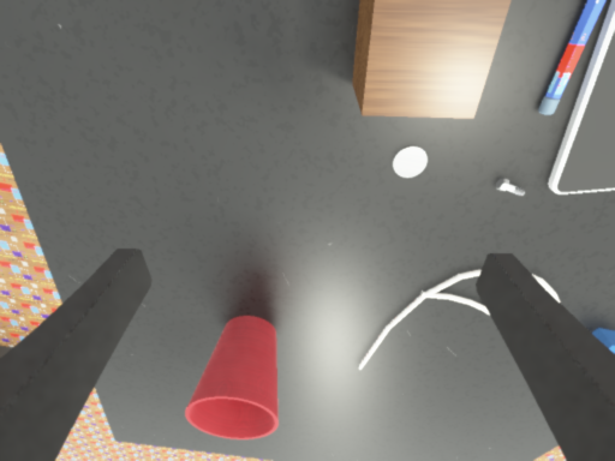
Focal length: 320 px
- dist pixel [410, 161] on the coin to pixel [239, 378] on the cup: 23 centimetres
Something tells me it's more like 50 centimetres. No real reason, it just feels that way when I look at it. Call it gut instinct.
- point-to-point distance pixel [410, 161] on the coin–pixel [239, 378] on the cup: 23 centimetres
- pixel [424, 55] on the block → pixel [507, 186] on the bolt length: 14 centimetres
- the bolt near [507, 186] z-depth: 23 centimetres
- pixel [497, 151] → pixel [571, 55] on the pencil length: 6 centimetres
